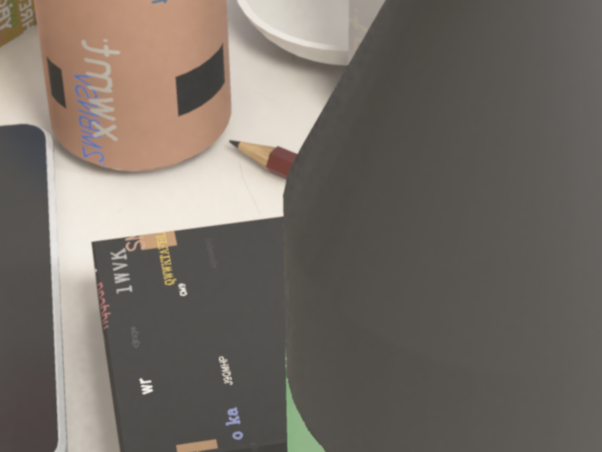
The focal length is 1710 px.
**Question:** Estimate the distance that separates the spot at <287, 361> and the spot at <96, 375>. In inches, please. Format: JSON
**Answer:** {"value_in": 8.6}

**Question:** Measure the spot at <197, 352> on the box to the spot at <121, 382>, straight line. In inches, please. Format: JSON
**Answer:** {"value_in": 0.9}

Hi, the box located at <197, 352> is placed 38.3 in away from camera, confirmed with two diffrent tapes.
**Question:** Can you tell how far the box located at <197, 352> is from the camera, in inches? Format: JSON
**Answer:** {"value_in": 38.3}

